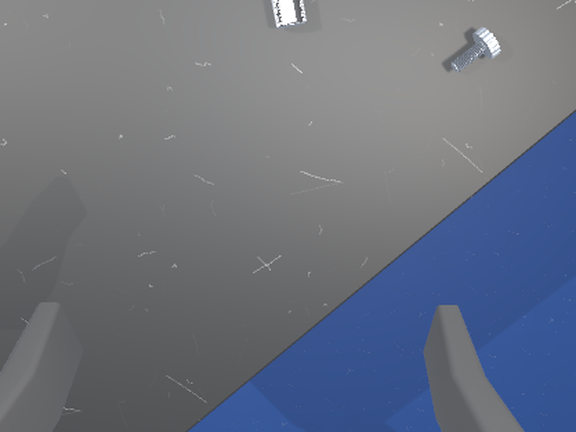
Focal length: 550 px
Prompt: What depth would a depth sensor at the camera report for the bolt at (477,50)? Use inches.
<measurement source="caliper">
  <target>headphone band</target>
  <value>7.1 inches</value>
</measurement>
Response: ~13 inches.

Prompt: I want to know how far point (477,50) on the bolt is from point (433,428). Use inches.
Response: ~47 inches.

